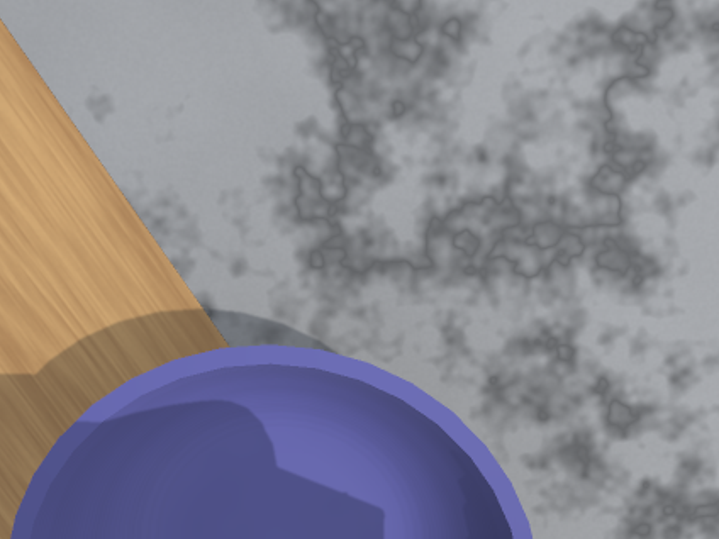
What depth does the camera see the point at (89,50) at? Approx. 133 millimetres.
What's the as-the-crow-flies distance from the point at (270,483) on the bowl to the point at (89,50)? Approx. 83 millimetres.
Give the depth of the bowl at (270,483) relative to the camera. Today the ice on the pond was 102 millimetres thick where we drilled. Approx. 141 millimetres.
